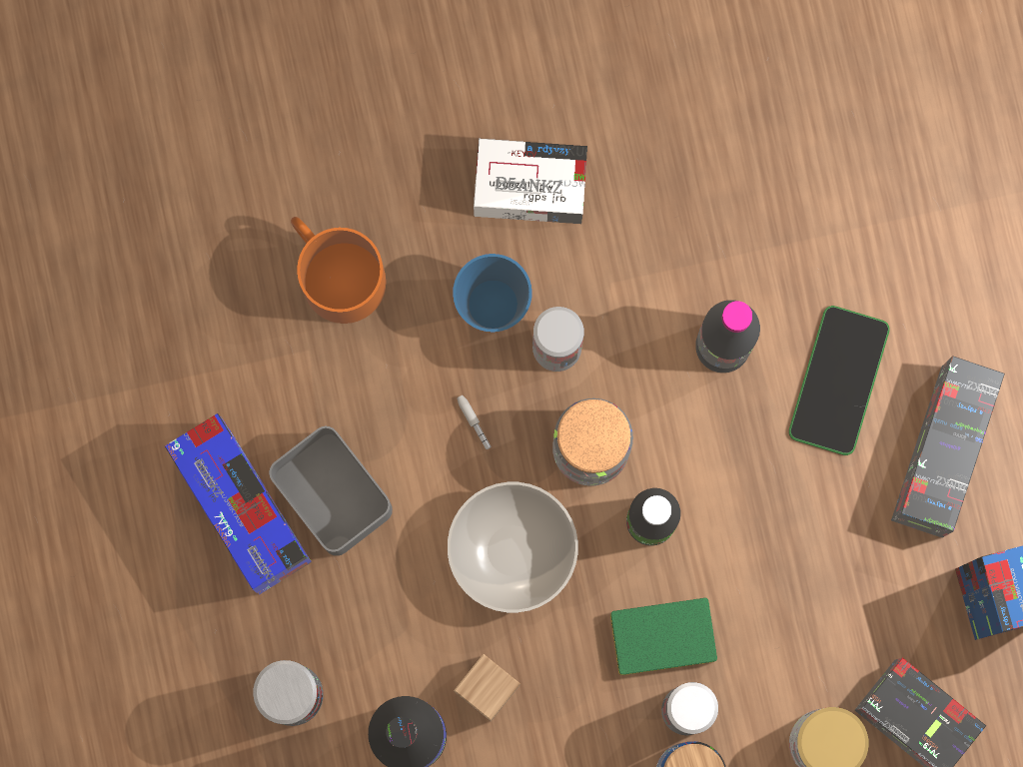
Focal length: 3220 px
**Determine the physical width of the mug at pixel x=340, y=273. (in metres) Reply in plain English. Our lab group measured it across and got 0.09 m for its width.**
0.09 m wide.

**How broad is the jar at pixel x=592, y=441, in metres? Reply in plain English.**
0.08 m

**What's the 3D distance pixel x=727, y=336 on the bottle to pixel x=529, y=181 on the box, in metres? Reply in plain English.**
It comes to 0.29 m.

